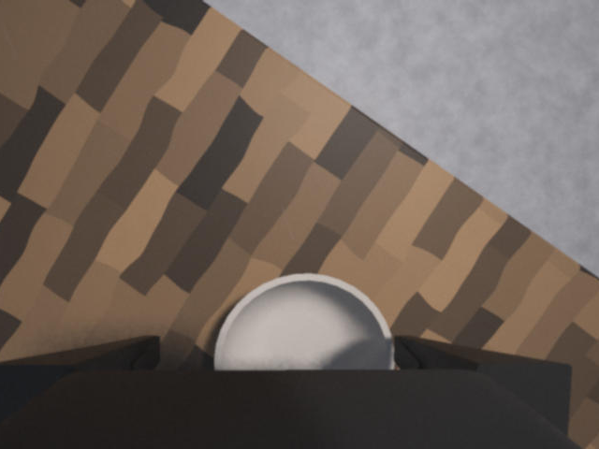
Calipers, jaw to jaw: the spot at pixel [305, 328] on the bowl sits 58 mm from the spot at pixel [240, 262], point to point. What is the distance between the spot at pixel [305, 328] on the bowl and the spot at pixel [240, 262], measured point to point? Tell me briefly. 58 mm, going by the figure you gave.
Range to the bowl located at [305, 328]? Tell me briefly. 191 mm.
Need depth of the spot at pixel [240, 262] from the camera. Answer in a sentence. It's 188 mm away.
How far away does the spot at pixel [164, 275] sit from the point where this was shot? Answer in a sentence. That's 184 mm.
